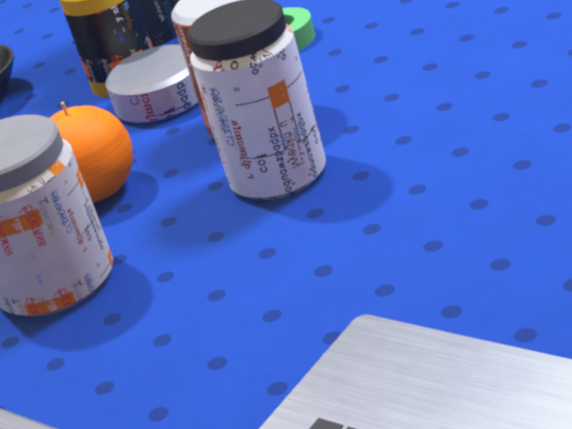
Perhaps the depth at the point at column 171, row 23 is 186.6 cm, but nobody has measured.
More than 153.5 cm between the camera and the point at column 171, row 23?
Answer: no
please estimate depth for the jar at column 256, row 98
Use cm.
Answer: 84.4 cm
